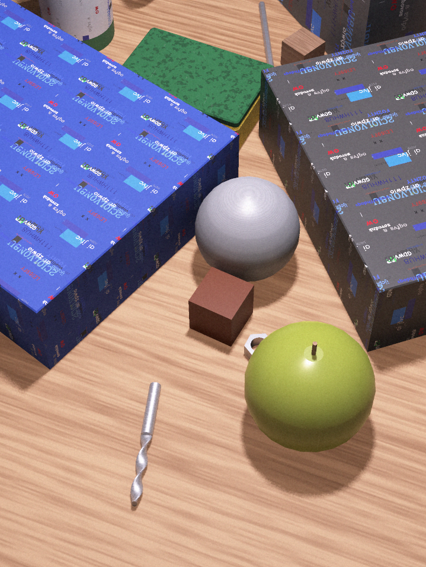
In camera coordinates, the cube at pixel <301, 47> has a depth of 79.5 centimetres.
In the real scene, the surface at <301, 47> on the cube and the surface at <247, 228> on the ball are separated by 21.3 centimetres, point to point.
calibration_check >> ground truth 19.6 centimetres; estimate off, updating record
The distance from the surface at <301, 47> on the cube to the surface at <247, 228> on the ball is 19.6 centimetres.
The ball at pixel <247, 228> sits 59.3 centimetres from the camera.
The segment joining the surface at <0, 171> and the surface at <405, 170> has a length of 23.3 centimetres.
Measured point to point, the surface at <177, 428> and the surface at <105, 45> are 31.5 centimetres apart.
